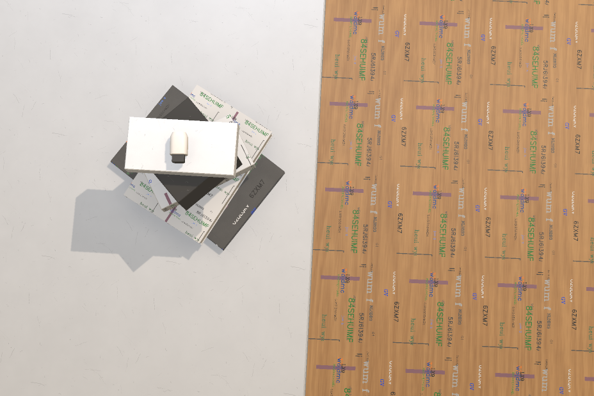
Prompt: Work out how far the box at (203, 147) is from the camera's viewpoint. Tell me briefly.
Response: 1.84 m.

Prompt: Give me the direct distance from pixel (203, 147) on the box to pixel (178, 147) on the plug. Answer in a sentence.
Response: The distance is about 0.04 m.

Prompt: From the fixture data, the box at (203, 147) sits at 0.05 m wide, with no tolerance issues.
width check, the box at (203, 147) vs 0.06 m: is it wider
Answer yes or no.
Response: no

